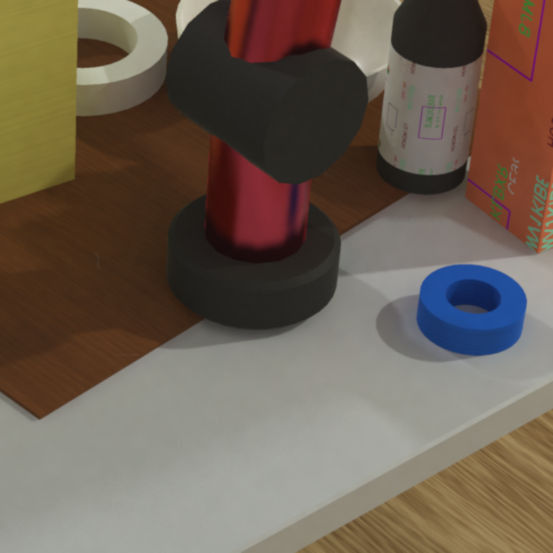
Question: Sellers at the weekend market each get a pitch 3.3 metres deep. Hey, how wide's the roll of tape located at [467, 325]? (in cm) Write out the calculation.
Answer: Distance ≈ 129.2 cm
Edge pixels: (418, 302), (524, 317)
Apparent size = sqrt((524 - 418)^2 + (317 - 302)^2) = 107 px
Focal length ≈ 2270 px
Actual size = distance * apparent size / focal length = 129.2 * 107 / 2270 = 6.1 cm
